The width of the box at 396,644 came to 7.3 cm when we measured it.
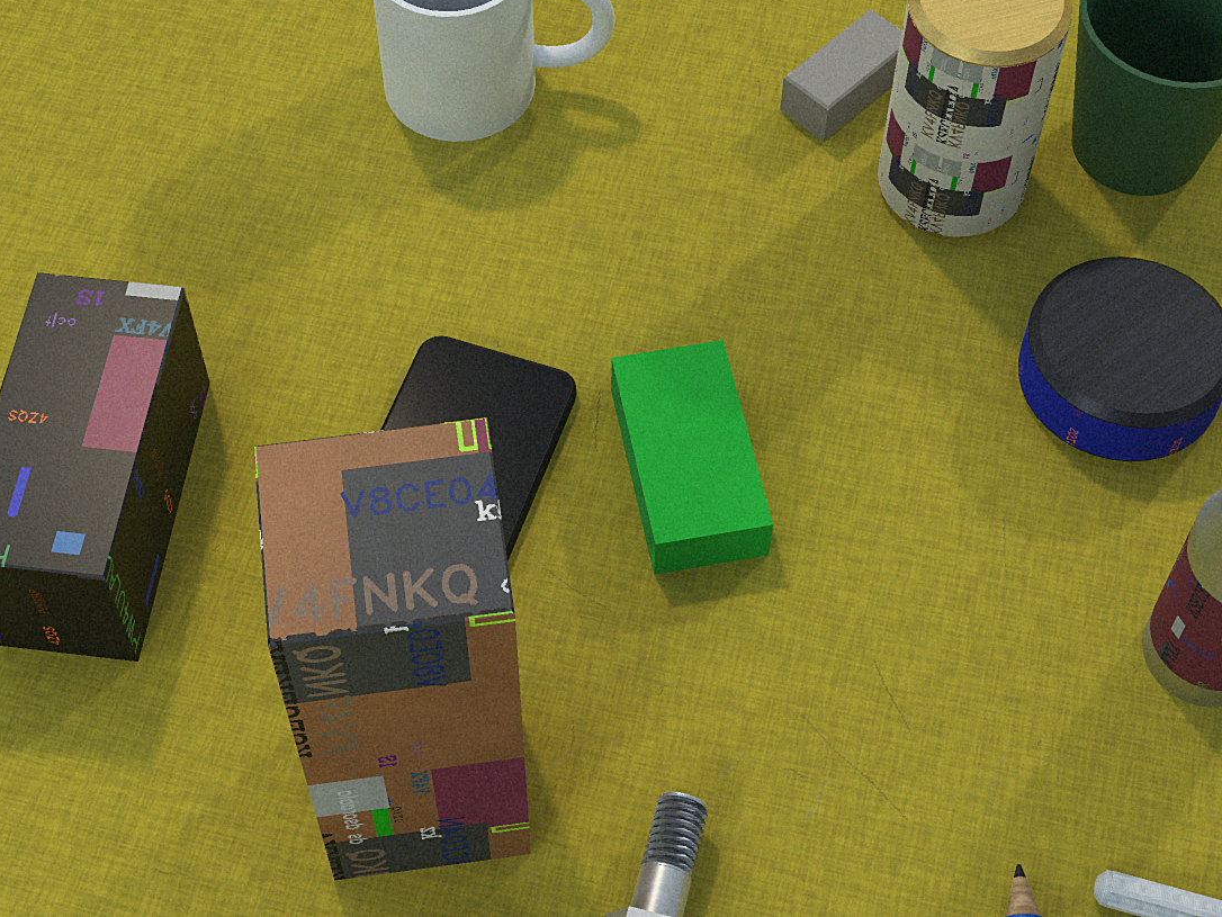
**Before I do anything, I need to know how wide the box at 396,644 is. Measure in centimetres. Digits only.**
7.3

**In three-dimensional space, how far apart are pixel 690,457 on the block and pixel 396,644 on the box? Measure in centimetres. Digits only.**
25

